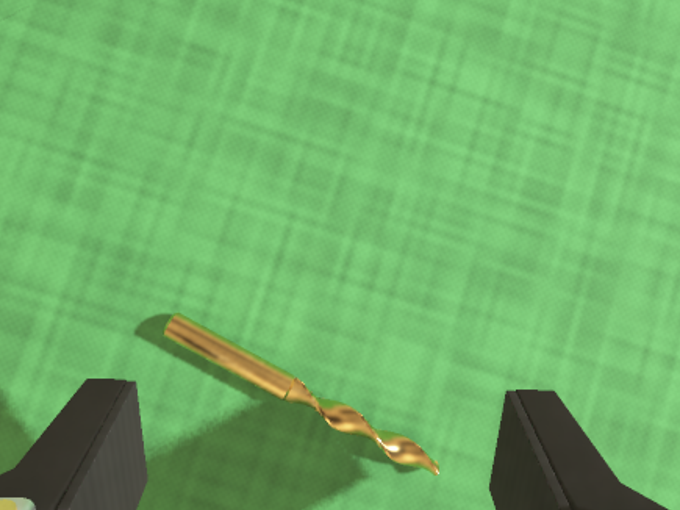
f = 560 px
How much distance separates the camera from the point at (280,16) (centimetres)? 13.1 cm
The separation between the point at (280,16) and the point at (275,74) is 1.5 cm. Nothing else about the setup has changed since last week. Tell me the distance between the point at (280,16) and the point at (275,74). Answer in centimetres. 1.5 cm
